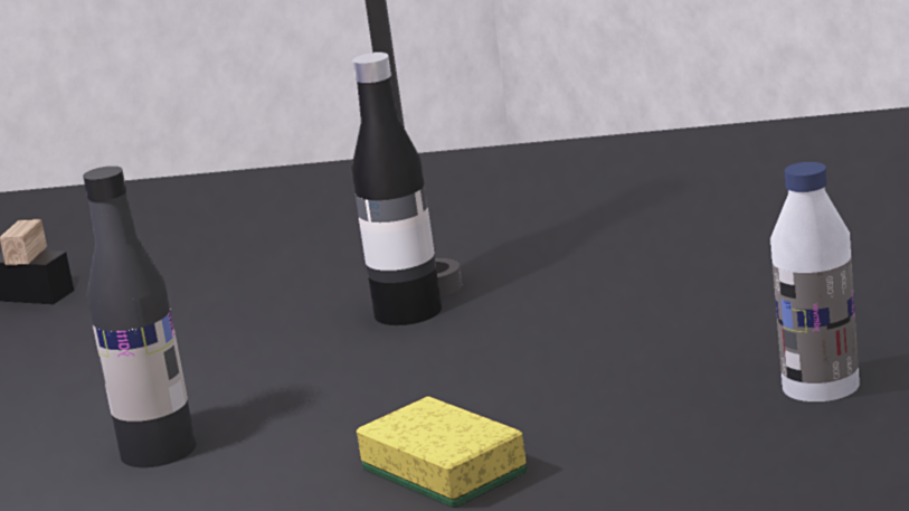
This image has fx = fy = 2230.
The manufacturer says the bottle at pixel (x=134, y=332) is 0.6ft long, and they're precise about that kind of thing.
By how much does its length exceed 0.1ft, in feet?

0.5ft

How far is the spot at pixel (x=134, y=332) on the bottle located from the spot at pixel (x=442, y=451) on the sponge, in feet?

0.7ft

